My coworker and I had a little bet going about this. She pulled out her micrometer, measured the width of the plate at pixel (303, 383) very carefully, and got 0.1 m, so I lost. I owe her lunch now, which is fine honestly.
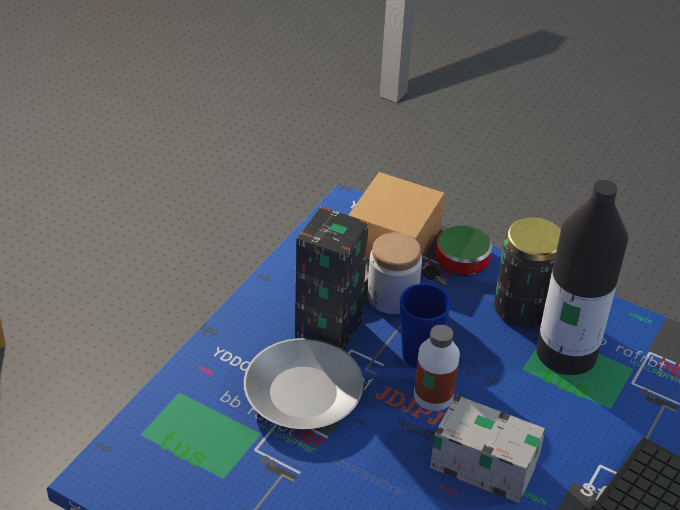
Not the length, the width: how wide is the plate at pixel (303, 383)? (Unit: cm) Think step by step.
Physical size = 10.0 cm (from the question)
Answer: 10.0 cm
